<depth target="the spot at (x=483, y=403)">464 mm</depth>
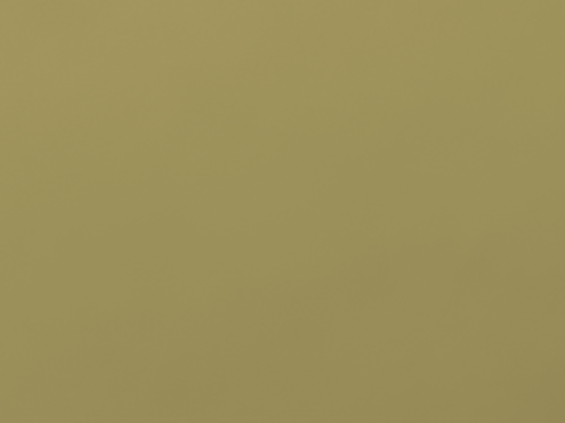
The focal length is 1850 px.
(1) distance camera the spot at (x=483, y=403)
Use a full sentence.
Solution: Seen from the camera, the spot at (x=483, y=403) lies at a depth of 464 mm.
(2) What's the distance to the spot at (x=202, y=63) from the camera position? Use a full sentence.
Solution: The depth of the spot at (x=202, y=63) is 370 mm.
